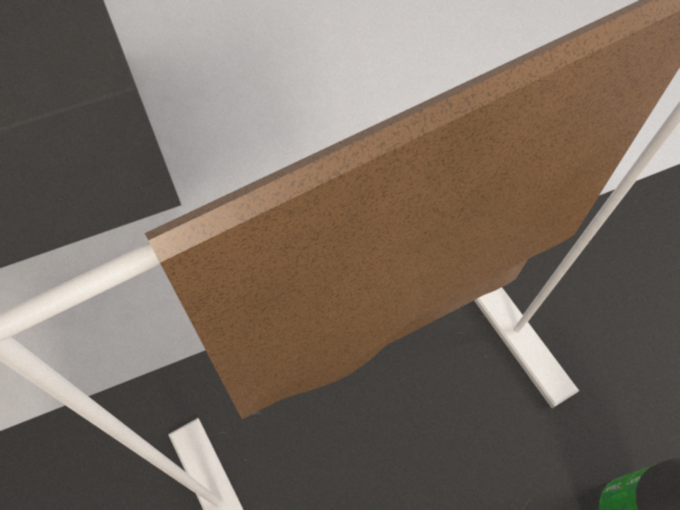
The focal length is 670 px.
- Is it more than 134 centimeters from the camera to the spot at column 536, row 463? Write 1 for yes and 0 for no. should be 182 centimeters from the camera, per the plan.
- 0
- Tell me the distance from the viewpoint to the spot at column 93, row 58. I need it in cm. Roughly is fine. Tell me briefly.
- The camera sees the spot at column 93, row 58 at a depth of 112 centimeters.
